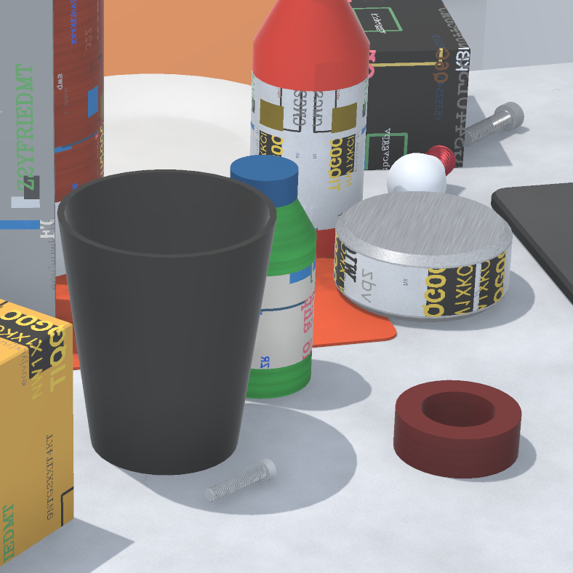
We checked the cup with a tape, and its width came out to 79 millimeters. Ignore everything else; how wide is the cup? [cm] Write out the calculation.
True size ≈ 7.9 cm, as given
Answer: 7.9 cm
